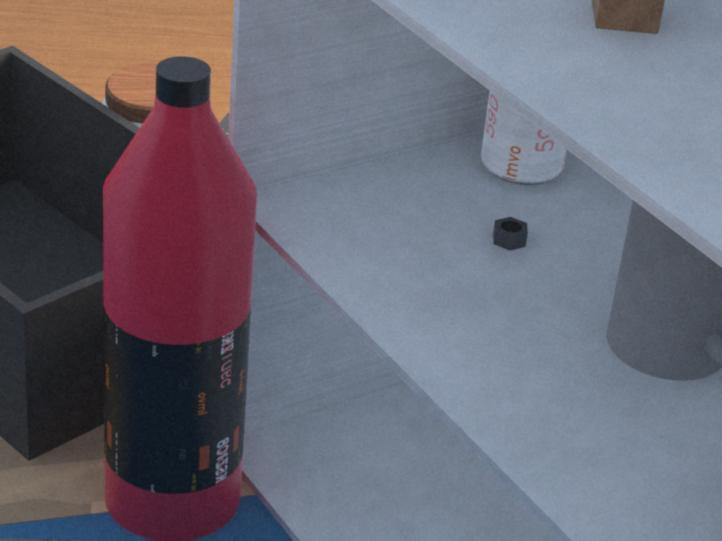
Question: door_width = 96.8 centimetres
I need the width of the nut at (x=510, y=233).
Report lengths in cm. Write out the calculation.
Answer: Distance ≈ 102.4 cm
Opposite edges: (493, 231), (526, 236)
Apparent size = √((526 - 493)² + (236 - 231)²) = 33 px
Focal length ≈ 1730 px
Physical size = distance · apparent size / focal length = 102.4 · 33 / 1730 = 2.0 cm
